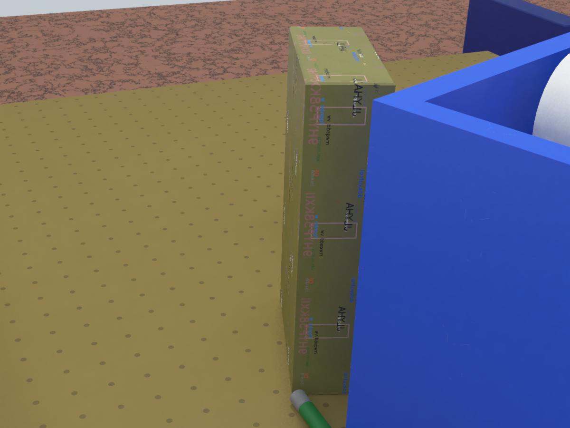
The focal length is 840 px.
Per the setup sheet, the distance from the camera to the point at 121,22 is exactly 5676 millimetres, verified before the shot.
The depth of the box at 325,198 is 472 millimetres.
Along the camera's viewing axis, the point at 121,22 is 5676 millimetres out.
